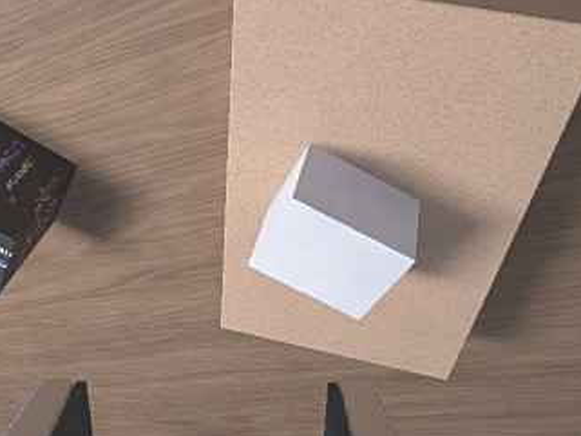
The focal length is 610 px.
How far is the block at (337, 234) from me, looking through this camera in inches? Roughly 10.8 in
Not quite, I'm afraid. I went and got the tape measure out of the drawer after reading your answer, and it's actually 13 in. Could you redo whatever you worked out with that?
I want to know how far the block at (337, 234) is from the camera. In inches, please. 13 in
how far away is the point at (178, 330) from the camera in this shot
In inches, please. Roughly 23.9 in
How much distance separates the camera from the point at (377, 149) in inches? Roughly 14 in
